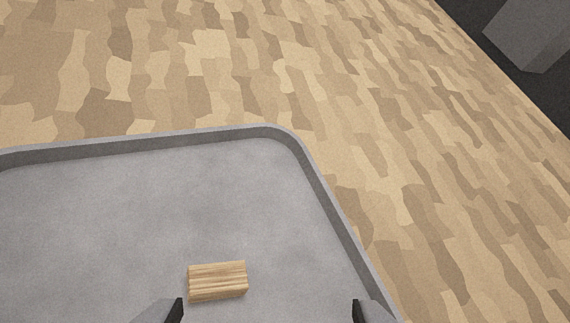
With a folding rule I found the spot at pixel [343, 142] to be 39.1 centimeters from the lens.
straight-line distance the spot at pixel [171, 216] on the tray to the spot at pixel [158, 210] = 1.1 centimeters
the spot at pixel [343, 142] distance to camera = 39.1 centimeters
